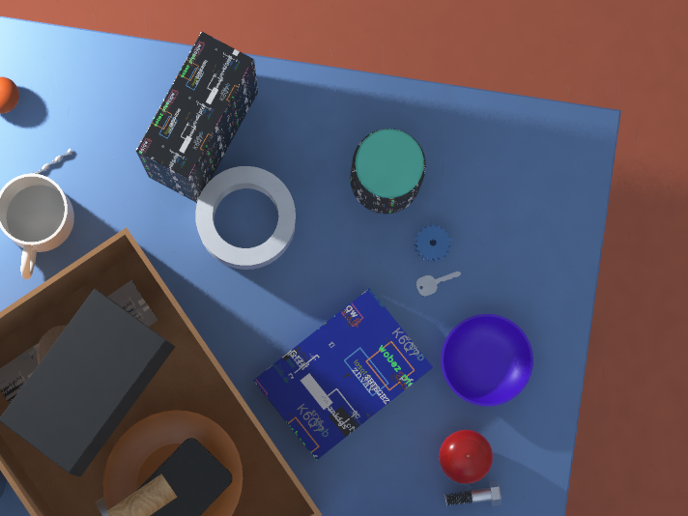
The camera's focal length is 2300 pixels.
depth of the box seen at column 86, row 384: 2.49 m
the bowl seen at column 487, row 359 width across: 0.11 m
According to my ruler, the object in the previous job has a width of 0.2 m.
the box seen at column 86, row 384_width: 0.11 m
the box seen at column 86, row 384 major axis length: 0.18 m
